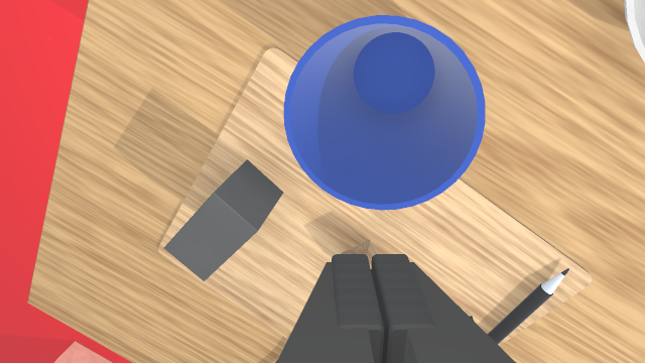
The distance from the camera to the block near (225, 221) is 27.1 cm.
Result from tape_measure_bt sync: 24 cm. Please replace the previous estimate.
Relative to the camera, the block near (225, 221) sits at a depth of 24 cm.
